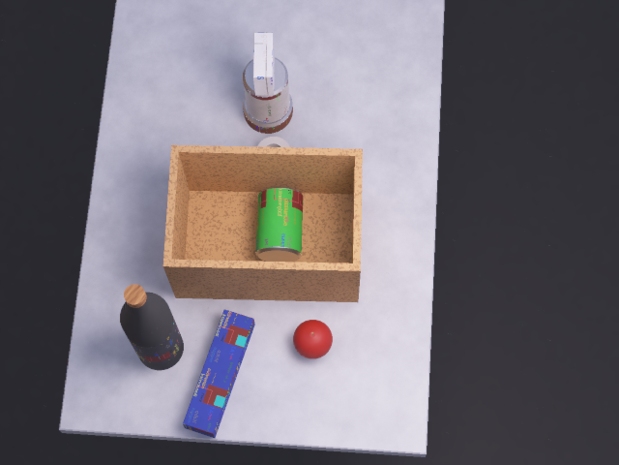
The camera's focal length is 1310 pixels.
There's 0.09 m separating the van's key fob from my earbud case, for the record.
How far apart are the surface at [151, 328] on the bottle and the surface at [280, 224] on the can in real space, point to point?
My estimate is 0.31 m.
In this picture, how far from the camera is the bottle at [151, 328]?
Roughly 1.92 m from the viewpoint.
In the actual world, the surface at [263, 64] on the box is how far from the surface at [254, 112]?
approx 0.15 m
